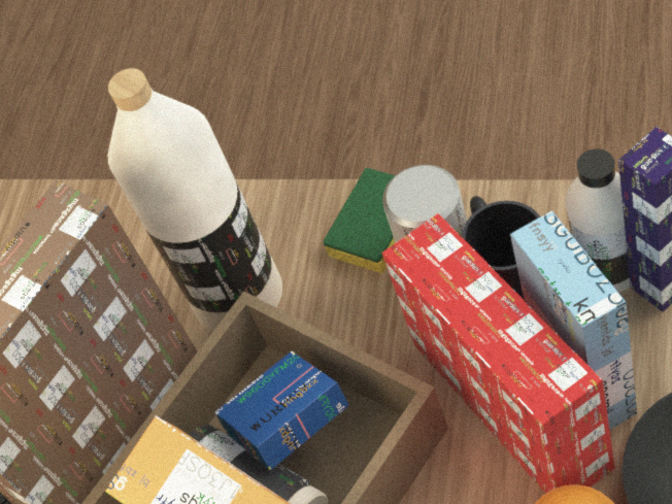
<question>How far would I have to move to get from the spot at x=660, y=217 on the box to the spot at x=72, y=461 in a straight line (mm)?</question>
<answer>Just about 503 millimeters.</answer>
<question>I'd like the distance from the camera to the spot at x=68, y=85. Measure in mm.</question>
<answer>The camera is 2626 millimeters from the spot at x=68, y=85.</answer>
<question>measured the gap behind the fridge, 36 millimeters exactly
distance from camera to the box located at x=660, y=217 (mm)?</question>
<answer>1086 millimeters from the camera.</answer>
